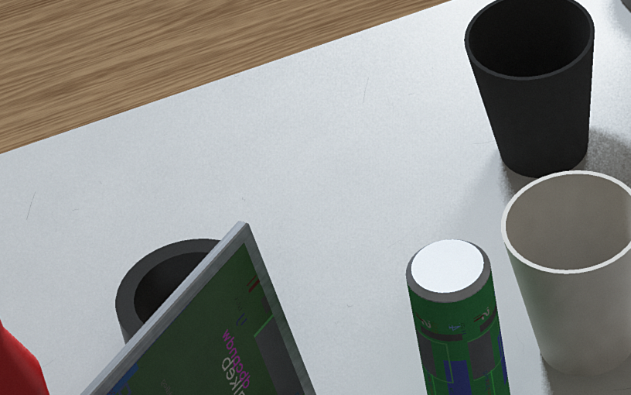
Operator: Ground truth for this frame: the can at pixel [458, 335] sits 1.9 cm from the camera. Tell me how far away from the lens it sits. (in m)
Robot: Roughly 1.9 m. The 1.9 cm figure must have the wrong number or unit.
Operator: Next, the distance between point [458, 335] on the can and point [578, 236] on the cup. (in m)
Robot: 0.14 m.
